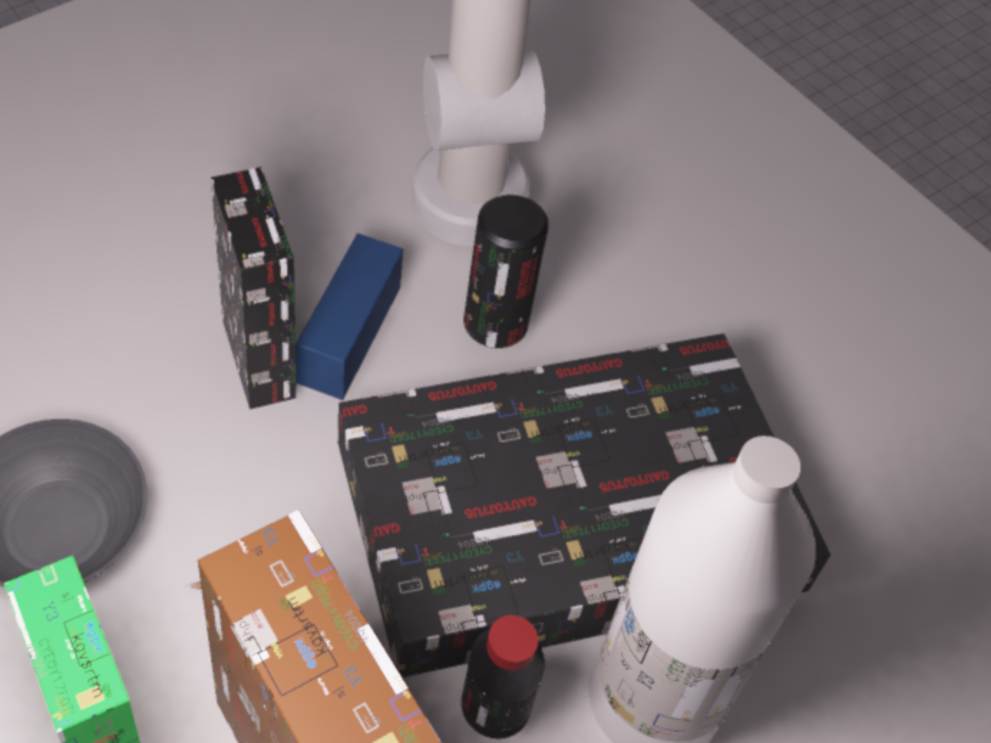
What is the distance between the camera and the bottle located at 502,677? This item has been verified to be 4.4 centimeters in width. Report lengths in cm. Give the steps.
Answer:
True size = 4.4 cm (from the question)
Opposite edges: (468, 668), (538, 685)
Size in pixels = √((538 - 468)² + (685 - 668)²) = 72 px
Focal length ≈ 1410 px
Distance = focal length × true size / size in pixels = 1410 × 4.4 / 72 = 86.2 cm
